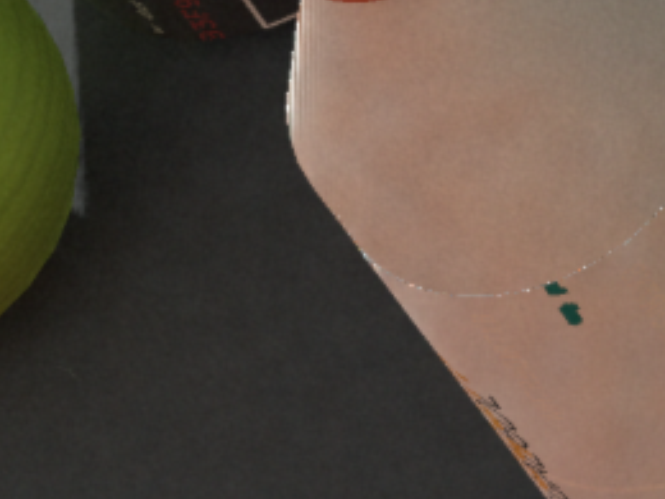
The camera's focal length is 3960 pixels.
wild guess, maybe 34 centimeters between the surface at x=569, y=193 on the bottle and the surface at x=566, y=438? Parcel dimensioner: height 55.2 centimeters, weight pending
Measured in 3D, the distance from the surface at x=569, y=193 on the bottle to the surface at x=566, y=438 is 6.2 centimeters.
